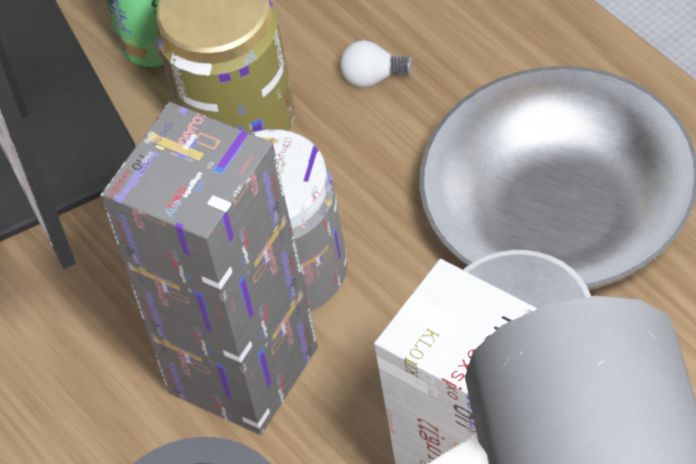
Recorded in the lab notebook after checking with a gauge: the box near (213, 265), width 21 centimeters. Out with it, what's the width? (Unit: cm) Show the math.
True size ~ 21.0 cm (as stated)
Answer: 21.0 cm
